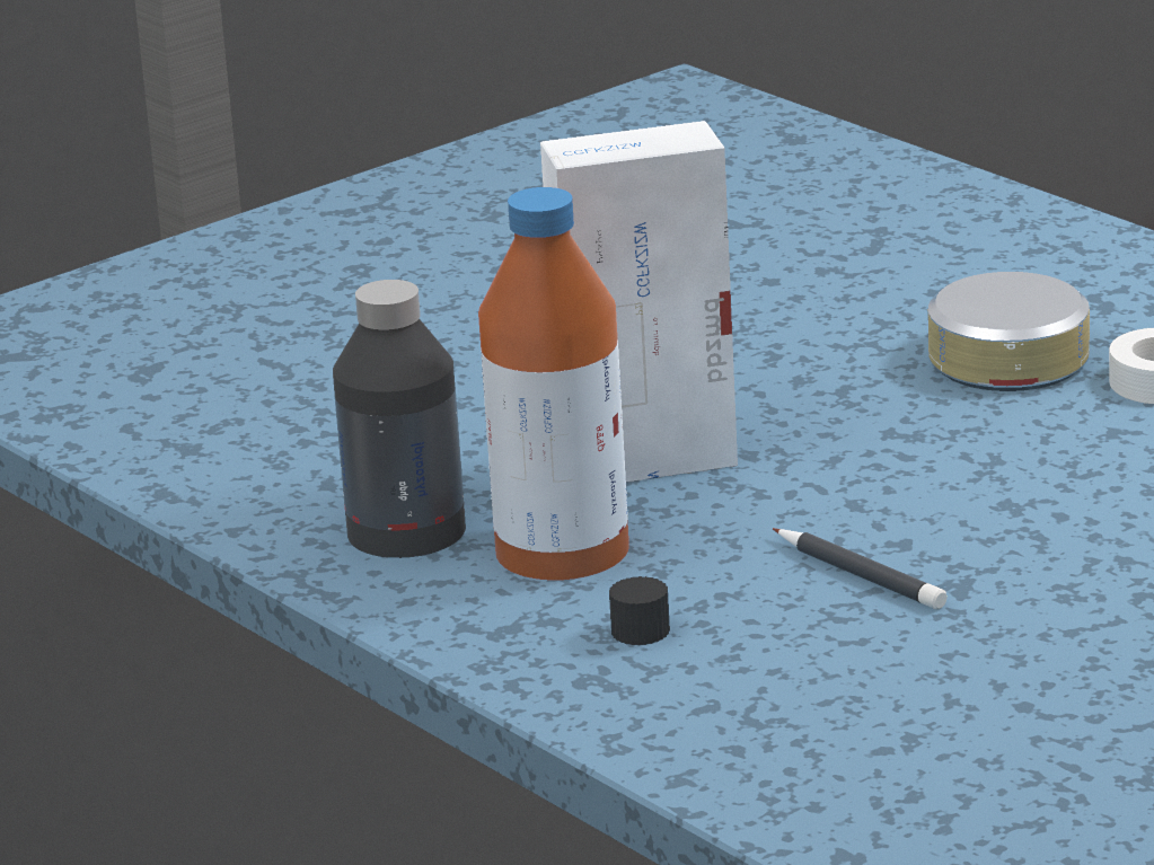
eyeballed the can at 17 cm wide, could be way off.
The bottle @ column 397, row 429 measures 6 cm across.
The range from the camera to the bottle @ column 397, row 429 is 183 cm.
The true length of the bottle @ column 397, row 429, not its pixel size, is 13 cm.
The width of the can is 8 cm.
